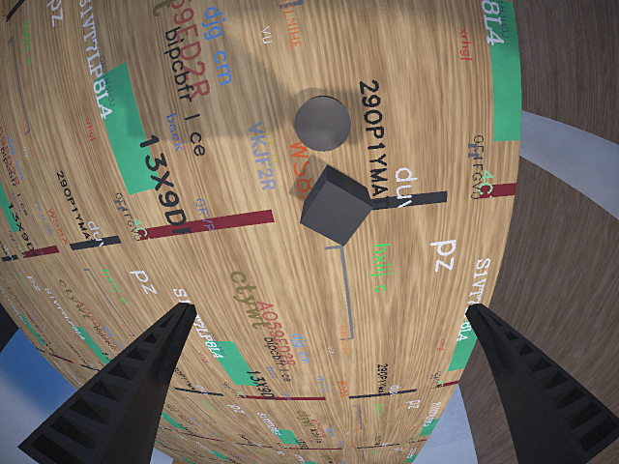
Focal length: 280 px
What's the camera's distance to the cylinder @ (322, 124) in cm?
16.6
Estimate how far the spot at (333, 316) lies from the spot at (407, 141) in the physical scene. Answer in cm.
18.6
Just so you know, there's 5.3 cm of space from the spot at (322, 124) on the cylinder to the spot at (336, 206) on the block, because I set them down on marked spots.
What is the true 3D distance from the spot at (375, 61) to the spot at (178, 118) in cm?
15
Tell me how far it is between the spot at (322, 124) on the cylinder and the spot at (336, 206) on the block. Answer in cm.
5.3
